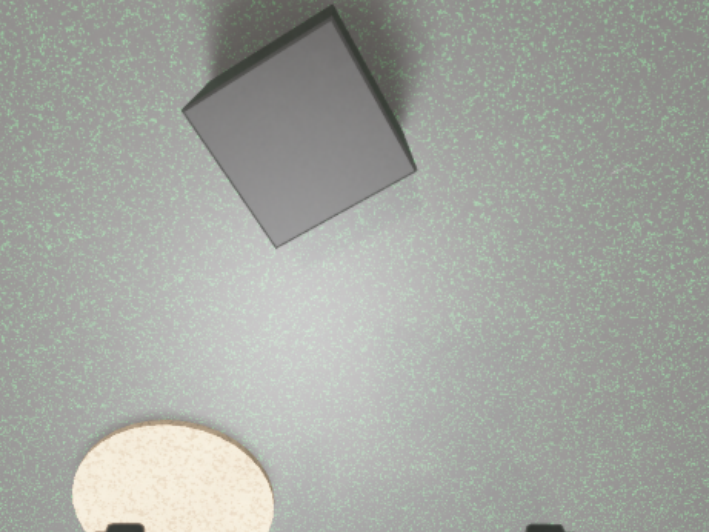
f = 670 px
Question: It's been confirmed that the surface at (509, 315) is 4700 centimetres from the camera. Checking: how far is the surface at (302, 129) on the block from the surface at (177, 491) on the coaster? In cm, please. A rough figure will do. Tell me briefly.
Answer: Around 21 centimetres, point to point.

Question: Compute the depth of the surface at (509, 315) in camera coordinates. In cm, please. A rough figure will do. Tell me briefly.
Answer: Roughly 30 centimetres. The 4700 centimetres figure must have the wrong number or unit.

